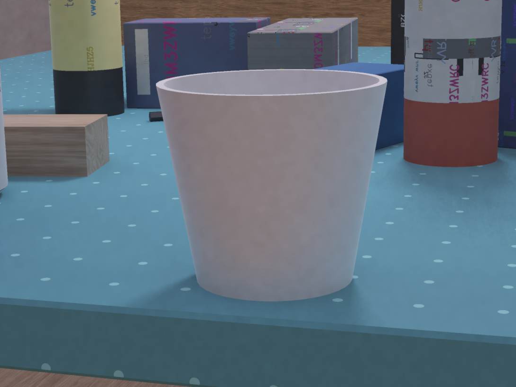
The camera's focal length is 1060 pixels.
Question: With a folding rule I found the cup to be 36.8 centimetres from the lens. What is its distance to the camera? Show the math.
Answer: Depth ~ 36.8 cm (from the question)
There's nothing to calculate: the depth is 36.8 cm.
